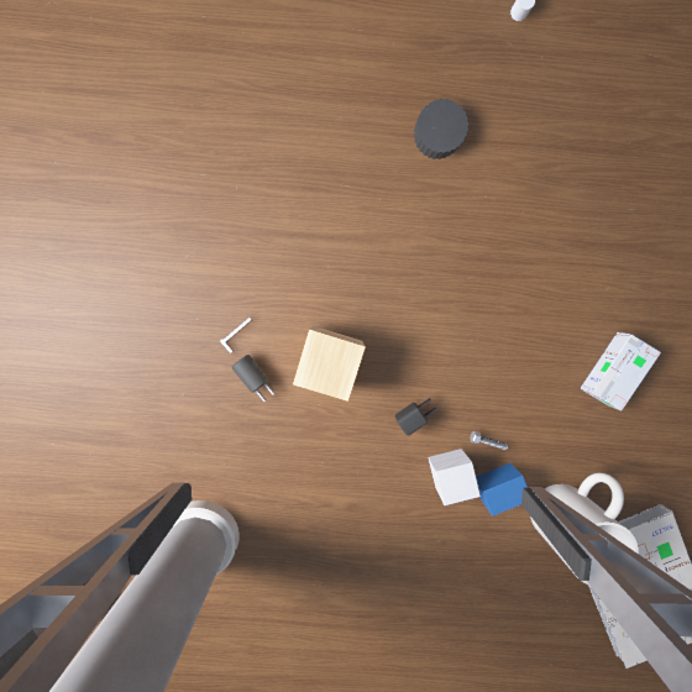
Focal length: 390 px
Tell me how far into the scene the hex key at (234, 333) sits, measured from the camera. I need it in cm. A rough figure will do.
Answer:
Around 45 centimetres.
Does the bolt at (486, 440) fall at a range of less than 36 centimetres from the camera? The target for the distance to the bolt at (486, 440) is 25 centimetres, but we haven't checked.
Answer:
No.
